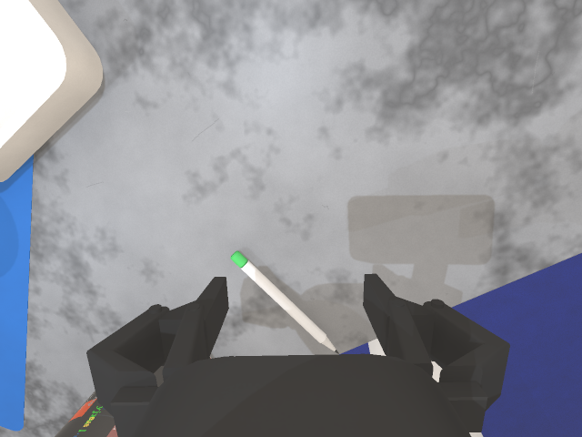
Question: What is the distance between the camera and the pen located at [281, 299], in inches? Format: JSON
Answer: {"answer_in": 8}

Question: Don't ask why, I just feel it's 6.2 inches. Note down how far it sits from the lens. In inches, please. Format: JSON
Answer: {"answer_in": 8}

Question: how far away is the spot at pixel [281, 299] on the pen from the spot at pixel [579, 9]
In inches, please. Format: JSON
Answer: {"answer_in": 9}

